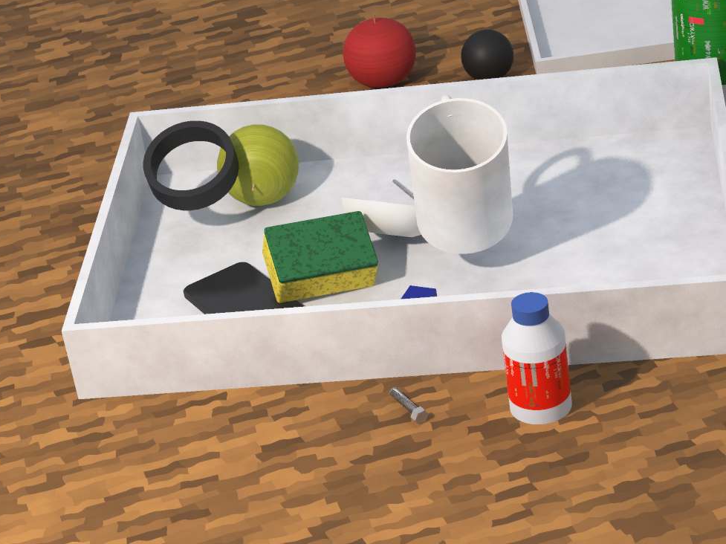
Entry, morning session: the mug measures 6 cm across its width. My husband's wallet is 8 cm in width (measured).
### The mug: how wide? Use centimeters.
6

